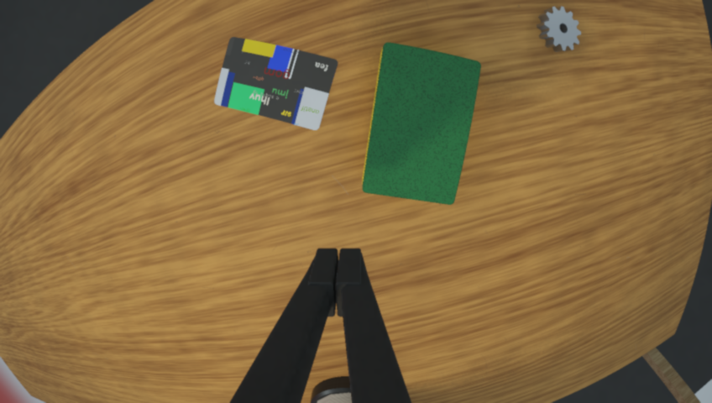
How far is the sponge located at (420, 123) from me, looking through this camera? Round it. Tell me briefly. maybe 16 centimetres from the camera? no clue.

Relative to the camera, the sponge located at (420, 123) sits at a depth of 19 centimetres.

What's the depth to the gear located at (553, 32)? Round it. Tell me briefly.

Along the camera's viewing axis, the gear located at (553, 32) is 18 centimetres out.

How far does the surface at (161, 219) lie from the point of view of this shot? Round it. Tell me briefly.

Relative to the camera, the surface at (161, 219) sits at a depth of 25 centimetres.

